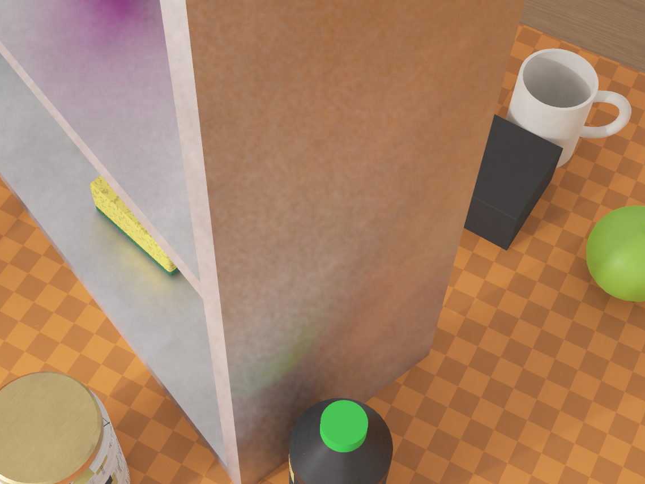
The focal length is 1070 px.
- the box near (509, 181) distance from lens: 88.4cm
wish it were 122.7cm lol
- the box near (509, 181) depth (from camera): 88.4cm
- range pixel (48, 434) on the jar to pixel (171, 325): 18.2cm
